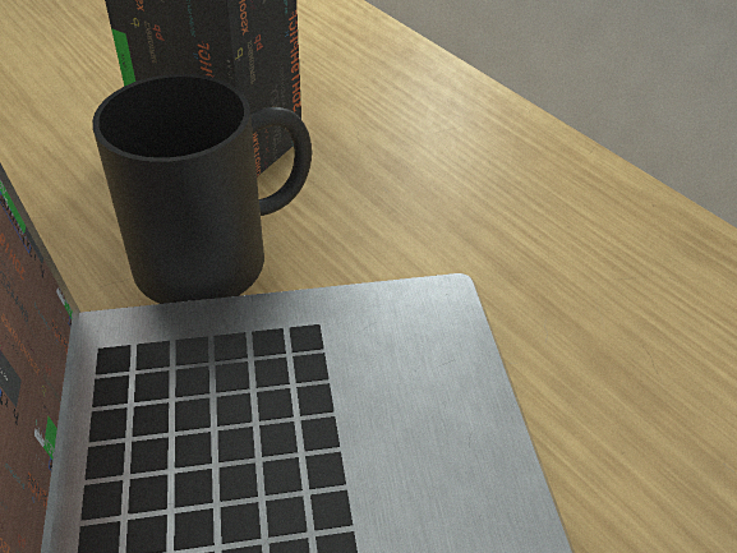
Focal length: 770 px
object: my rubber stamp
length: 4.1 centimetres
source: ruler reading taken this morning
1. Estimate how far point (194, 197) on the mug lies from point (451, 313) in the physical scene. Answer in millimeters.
144
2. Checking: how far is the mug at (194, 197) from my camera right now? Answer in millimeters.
367
